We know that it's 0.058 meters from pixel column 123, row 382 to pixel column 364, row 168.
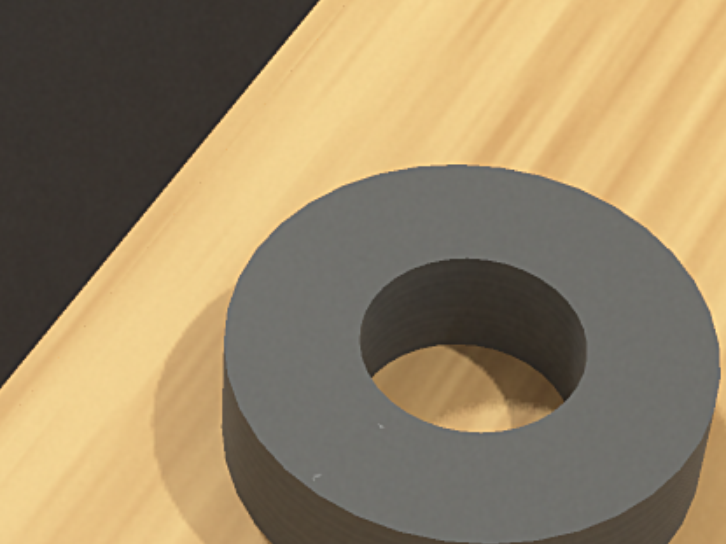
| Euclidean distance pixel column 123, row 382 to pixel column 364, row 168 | 0.058 meters |
